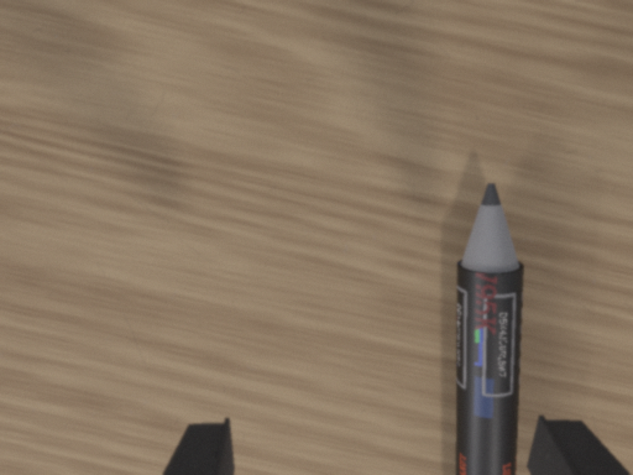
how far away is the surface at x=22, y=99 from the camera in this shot About 143 mm.
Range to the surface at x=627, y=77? About 136 mm.
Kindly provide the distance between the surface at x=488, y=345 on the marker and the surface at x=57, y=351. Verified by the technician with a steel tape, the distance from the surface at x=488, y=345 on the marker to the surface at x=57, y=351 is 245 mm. 245 mm.
